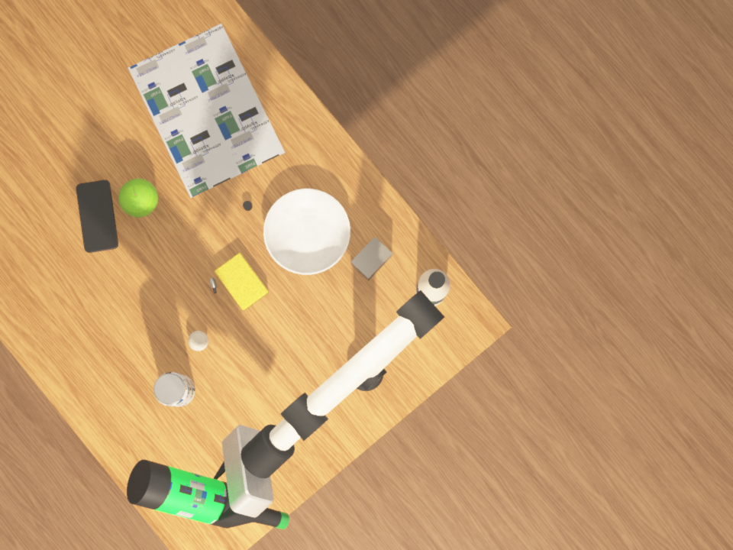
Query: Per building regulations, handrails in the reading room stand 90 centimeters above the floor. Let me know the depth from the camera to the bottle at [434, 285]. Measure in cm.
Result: 247 centimeters.
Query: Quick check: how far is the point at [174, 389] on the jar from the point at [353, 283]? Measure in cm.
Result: 42 centimeters.
